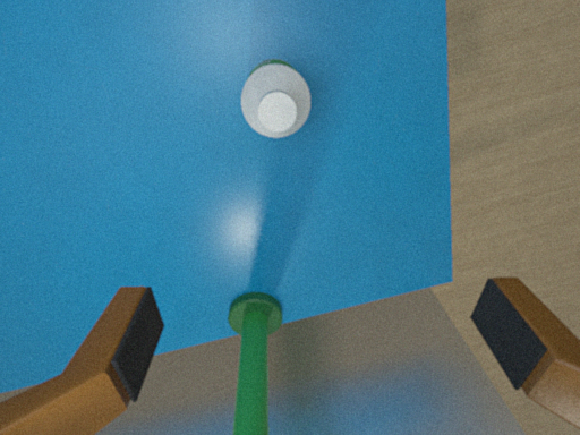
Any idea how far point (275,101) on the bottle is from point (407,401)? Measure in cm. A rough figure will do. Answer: about 52 centimeters
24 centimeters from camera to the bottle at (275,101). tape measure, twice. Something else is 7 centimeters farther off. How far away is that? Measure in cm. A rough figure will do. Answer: 31 centimeters
